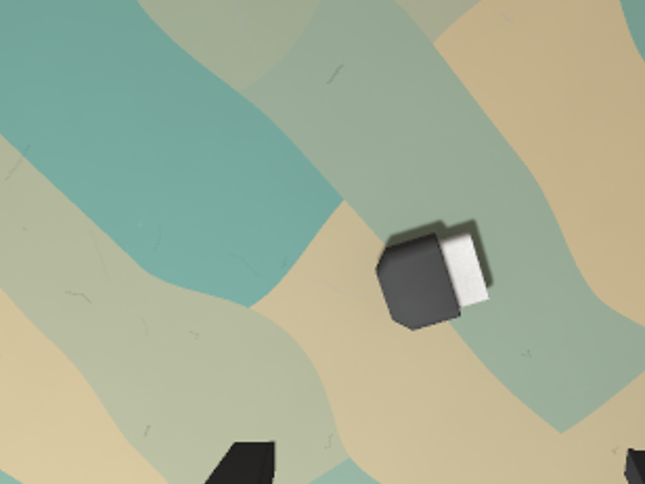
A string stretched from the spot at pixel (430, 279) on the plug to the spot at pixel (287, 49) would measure 9.5 cm.
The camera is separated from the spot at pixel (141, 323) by 34.9 cm.
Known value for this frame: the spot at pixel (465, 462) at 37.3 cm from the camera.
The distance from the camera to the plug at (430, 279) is 33.2 cm.
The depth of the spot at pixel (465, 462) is 37.3 cm.
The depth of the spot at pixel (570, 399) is 36.1 cm.
